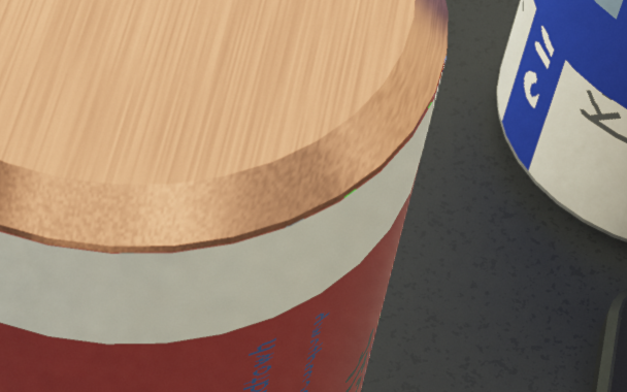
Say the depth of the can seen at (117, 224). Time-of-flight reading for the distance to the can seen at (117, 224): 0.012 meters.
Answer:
About 0.158 meters, going by the photo. Is 0.012 meters a typo?
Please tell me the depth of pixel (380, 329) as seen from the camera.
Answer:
Its depth is about 0.301 meters.
